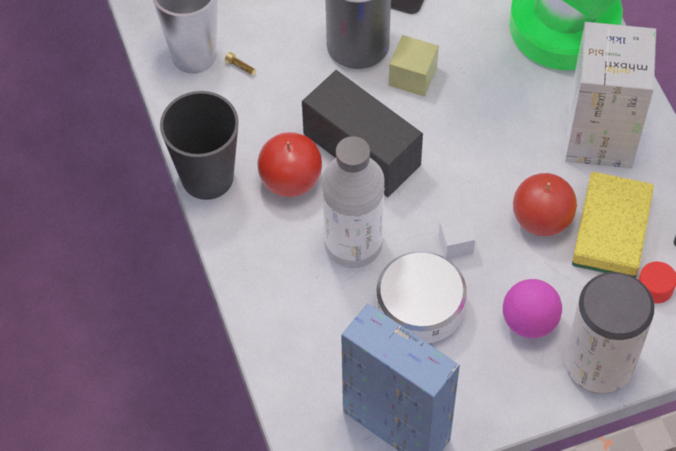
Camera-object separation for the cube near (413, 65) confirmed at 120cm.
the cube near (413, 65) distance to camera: 120cm
